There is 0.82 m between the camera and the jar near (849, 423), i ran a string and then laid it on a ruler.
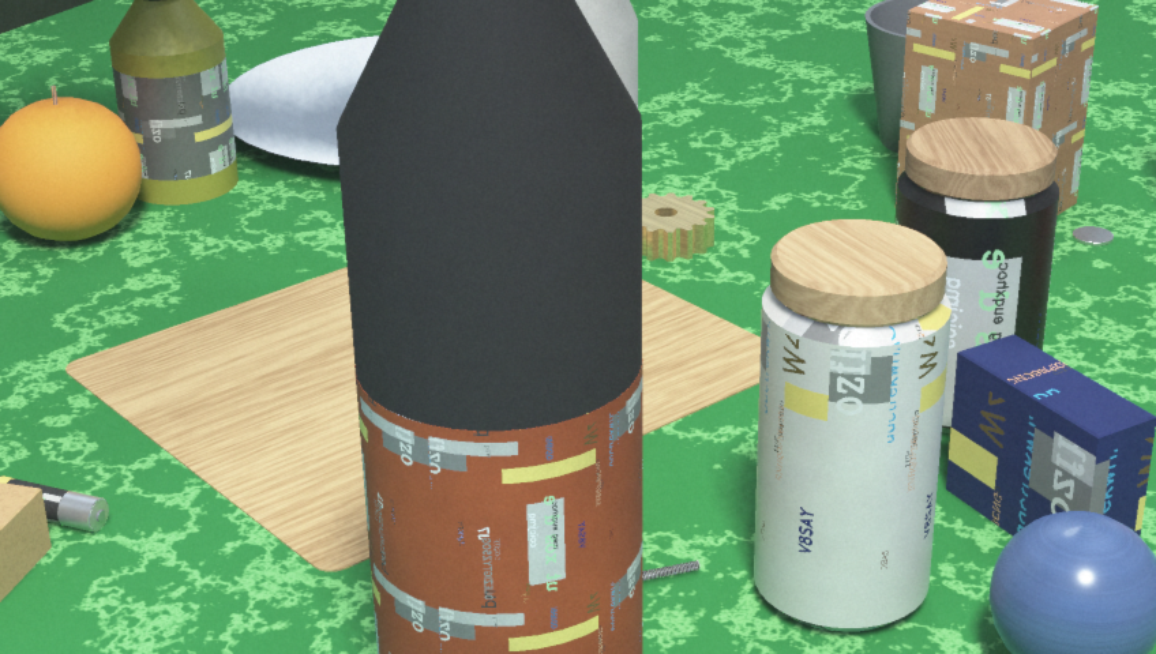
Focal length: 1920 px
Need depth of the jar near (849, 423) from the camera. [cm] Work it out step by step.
Depth = 82.0 cm (given)
Answer: 82.0 cm
